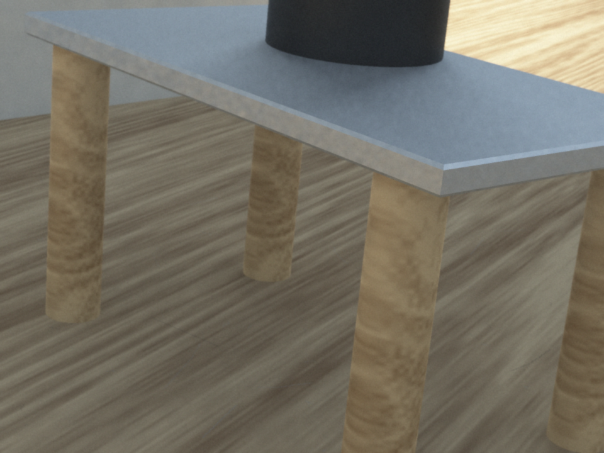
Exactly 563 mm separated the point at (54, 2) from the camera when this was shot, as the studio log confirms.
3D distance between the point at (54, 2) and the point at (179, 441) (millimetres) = 322
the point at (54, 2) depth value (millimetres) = 563
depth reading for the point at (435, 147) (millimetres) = 237
